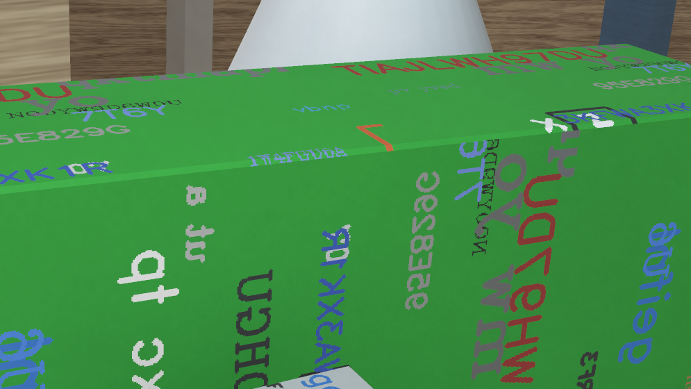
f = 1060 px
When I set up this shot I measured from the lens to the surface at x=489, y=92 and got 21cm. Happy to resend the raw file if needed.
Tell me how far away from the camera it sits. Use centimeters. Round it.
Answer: 21cm
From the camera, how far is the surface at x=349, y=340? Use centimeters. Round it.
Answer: 18cm
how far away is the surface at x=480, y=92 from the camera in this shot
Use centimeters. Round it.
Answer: 21cm
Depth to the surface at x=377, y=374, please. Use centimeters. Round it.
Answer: 19cm
